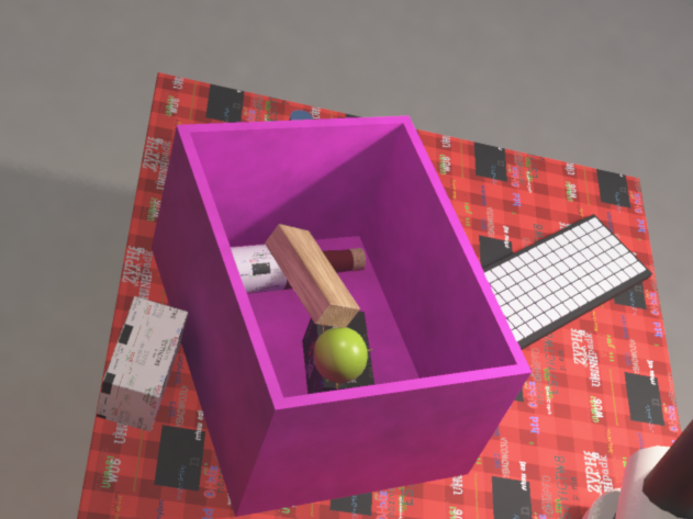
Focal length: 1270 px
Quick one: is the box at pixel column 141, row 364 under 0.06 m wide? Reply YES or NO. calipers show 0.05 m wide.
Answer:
YES.
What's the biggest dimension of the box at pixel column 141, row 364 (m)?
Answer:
About 0.11 m.
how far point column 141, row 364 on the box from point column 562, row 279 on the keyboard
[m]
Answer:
About 0.5 m.
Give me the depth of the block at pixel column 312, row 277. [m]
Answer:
About 1.12 m.
